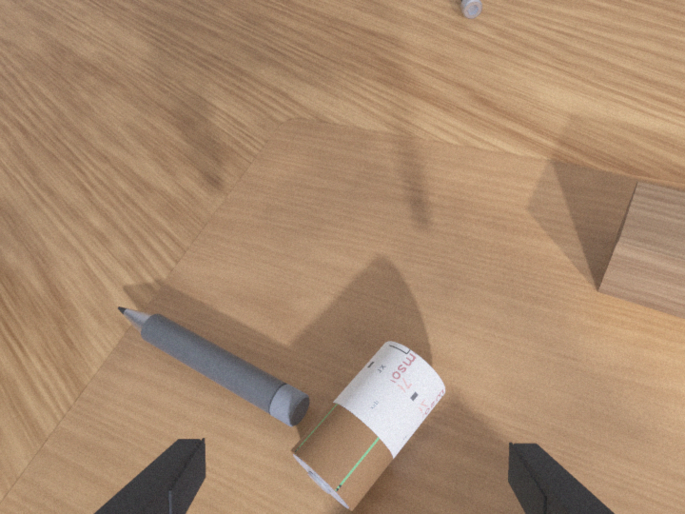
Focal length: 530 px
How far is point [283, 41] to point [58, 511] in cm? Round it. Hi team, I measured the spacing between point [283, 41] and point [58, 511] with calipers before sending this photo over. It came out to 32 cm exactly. 32
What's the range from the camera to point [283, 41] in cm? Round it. 39
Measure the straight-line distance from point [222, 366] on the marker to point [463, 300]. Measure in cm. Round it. 11
